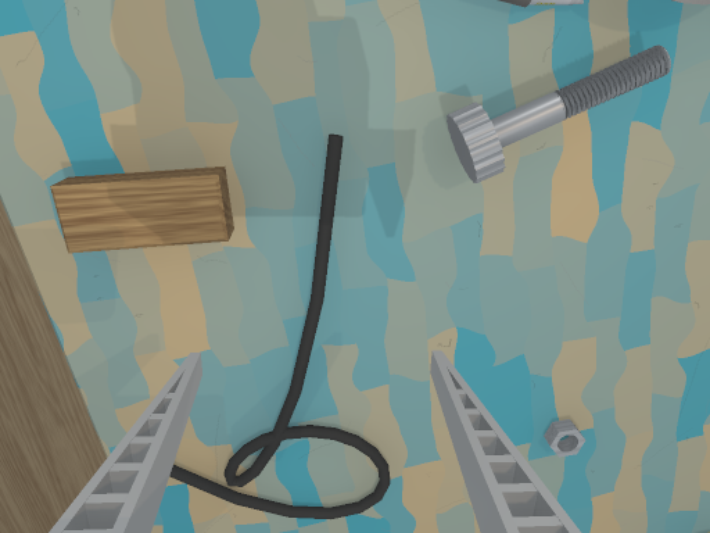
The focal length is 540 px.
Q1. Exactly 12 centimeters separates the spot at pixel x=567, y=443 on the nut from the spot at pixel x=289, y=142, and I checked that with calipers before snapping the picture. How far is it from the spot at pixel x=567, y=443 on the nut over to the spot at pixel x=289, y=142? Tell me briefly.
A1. Straight line: 12 centimeters.

